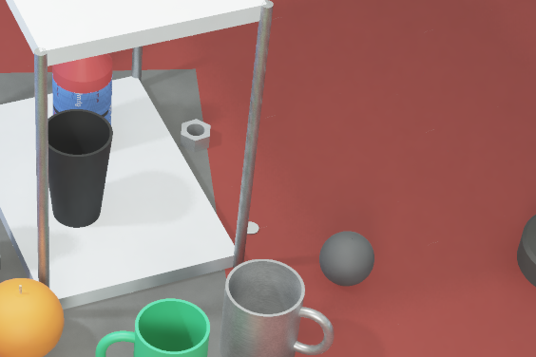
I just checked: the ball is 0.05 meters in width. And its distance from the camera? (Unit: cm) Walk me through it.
Physical size ≈ 5.0 cm (from the question)
Opposite edges: (327, 277), (365, 239)
Apparent size = √((365 − 327)² + (277 − 239)²) = 54 px
Focal length ≈ 1680 px
Depth = focal length × physical size ÷ apparent size = 1680 × 5.0 ÷ 54 = 155.6 cm
